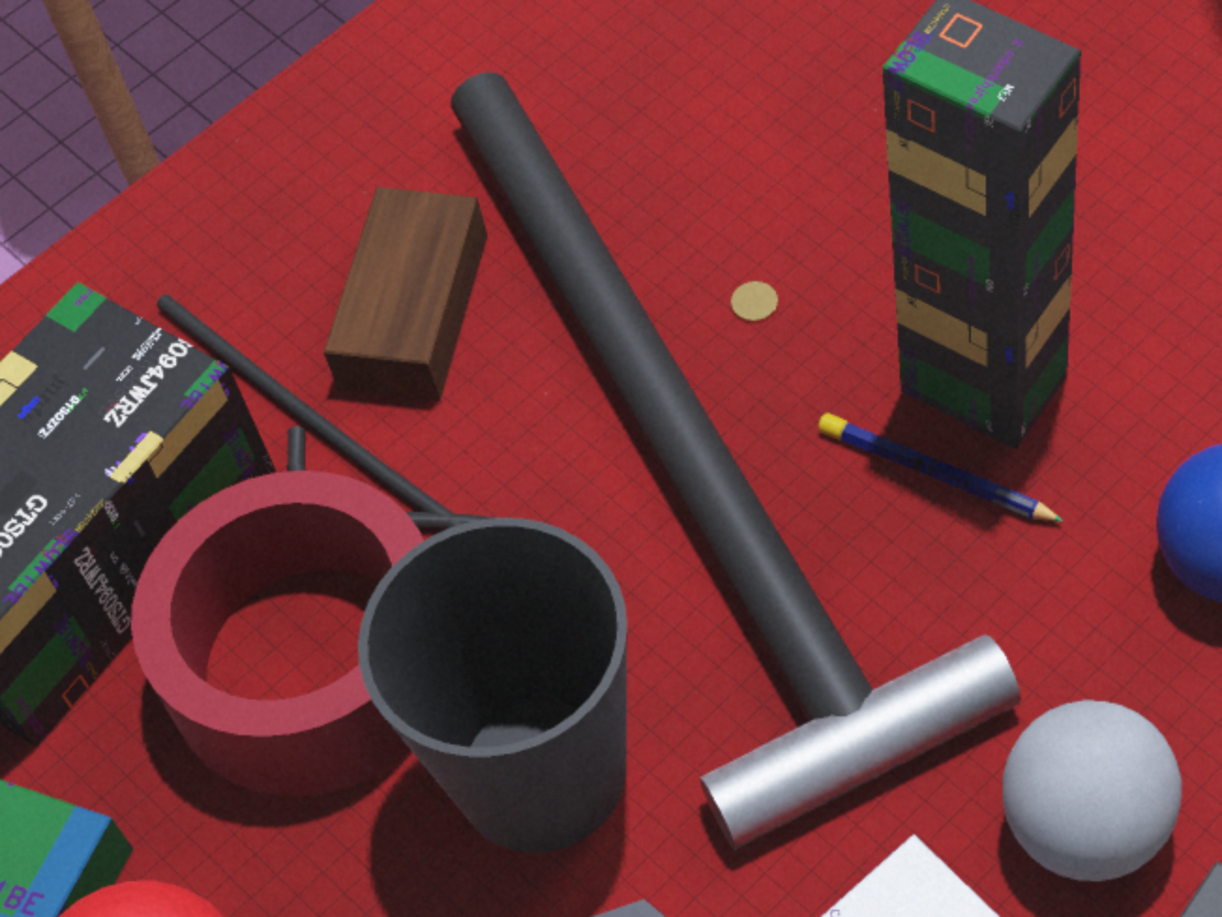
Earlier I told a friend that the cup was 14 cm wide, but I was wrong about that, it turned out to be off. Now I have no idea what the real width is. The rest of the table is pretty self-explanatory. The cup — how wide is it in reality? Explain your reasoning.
Depth: about 81.3 cm
Edge pixels: (366, 685), (626, 685)
Size in pixels = 626 - 366 = 260 px
Focal length: about 2620 px
Physical size = depth * size in pixels / focal length = 81.3 * 260 / 2620 = 8.1 cm
